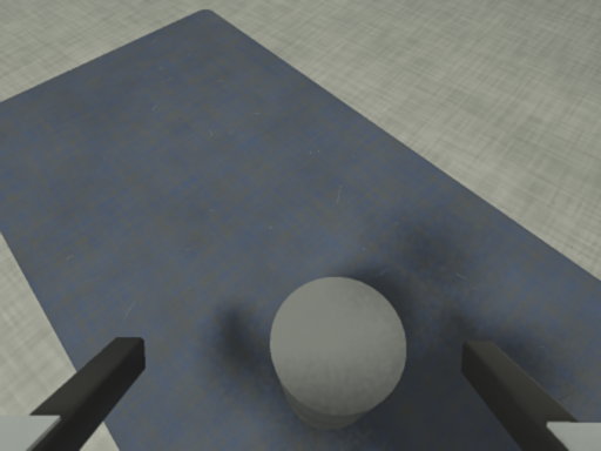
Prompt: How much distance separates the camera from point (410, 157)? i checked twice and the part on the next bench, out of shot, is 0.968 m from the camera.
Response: 0.262 m

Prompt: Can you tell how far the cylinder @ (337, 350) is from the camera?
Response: 0.121 m

